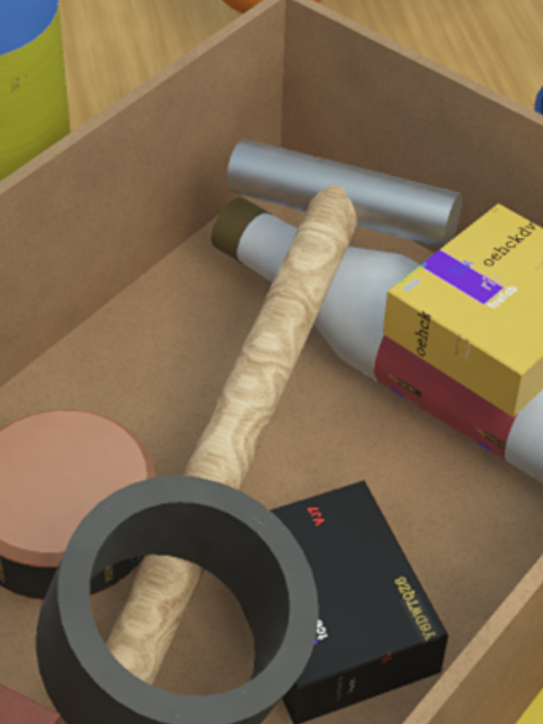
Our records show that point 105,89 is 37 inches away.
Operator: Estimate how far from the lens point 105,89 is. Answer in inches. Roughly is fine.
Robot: 37
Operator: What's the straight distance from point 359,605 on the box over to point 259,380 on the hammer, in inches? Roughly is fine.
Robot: 4
